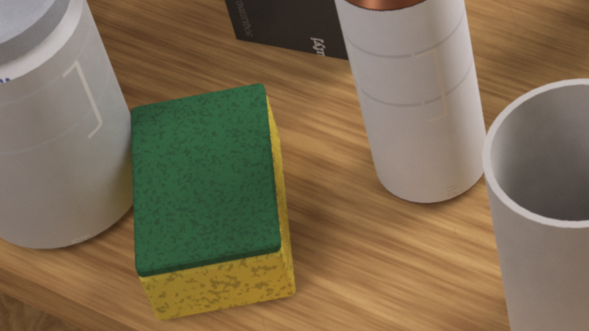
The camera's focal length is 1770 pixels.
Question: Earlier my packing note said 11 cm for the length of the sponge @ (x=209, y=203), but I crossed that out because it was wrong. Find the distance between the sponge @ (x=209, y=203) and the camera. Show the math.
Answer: True span ≈ 10.3 cm
Endpoints: (196, 95), (218, 309)
Span in pixels = √((218 − 196)² + (309 − 95)²) = 215 px
Distance = focal length × true span / span in pixels = 1770 × 10.3 / 215 = 84.8 cm
